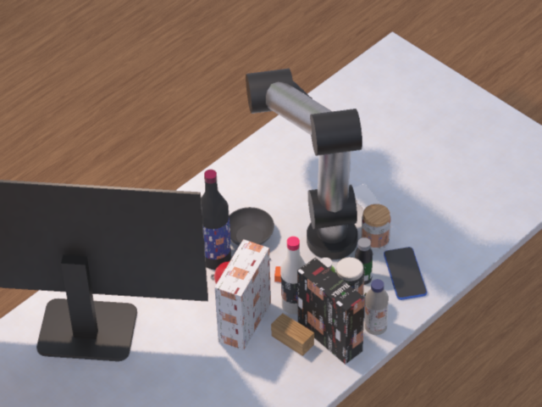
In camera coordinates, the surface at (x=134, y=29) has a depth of 18.8 feet.
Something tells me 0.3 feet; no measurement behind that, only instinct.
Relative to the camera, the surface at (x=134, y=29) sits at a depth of 18.8 feet.
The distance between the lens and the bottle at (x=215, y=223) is 13.4 feet.
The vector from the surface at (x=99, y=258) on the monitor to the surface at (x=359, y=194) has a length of 2.5 feet.
